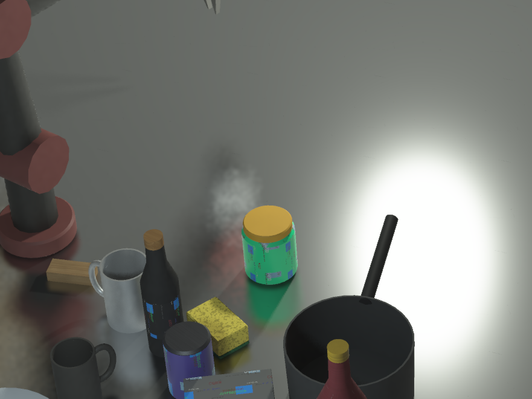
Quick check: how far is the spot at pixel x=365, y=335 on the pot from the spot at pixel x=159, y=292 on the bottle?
Around 0.33 metres

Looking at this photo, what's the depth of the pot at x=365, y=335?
Around 3.15 metres

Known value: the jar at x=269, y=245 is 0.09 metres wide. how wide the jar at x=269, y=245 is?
0.09 metres

